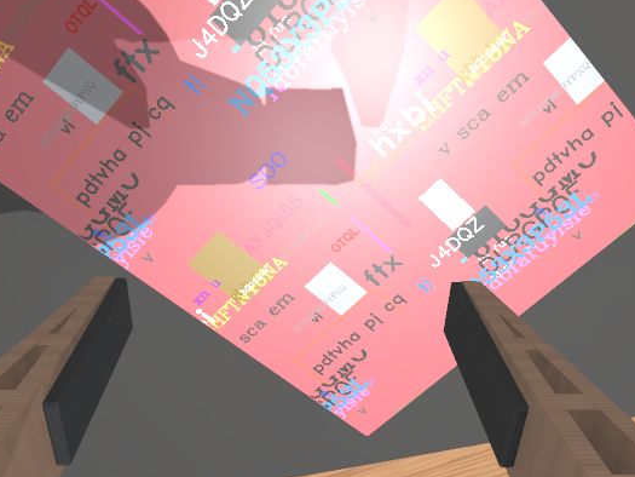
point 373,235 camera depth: 172 millimeters.
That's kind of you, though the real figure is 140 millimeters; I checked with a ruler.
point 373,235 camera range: 140 millimeters.
